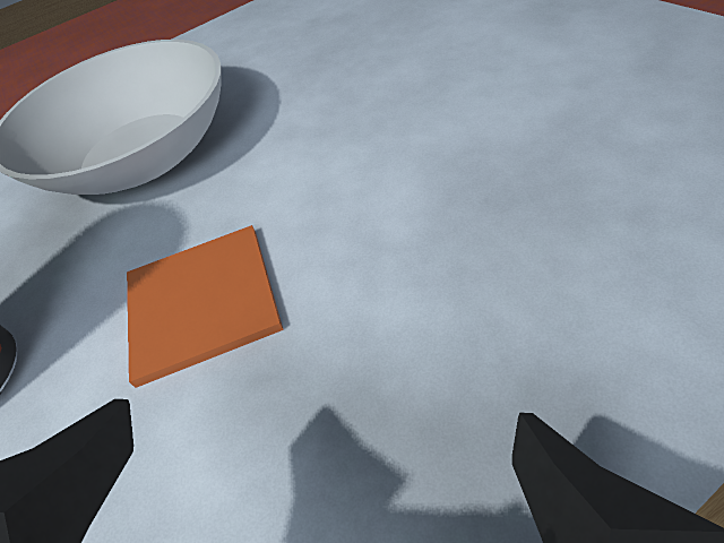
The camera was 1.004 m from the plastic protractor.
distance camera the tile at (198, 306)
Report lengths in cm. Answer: 20.9 centimetres.
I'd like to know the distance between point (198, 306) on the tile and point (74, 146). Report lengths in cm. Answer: 17 centimetres.
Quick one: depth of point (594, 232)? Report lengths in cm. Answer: 20.1 centimetres.
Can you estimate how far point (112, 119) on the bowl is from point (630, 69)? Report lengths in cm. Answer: 30.6 centimetres.
